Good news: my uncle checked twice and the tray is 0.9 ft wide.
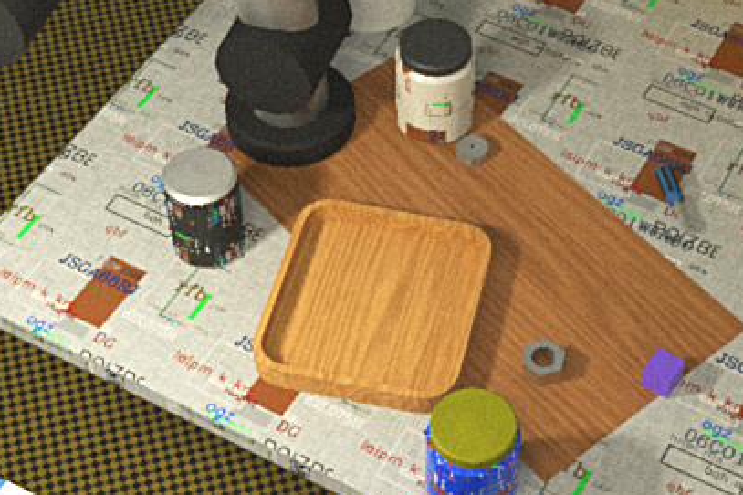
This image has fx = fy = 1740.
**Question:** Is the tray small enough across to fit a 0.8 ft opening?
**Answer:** No.

